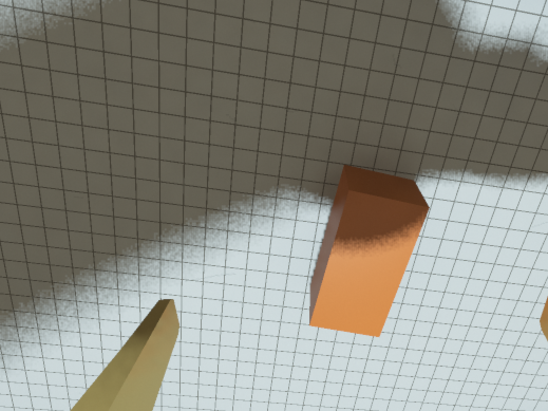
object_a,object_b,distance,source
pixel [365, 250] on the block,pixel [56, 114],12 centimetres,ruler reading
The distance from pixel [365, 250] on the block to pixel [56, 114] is 12 centimetres.
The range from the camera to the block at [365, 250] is 15 centimetres.
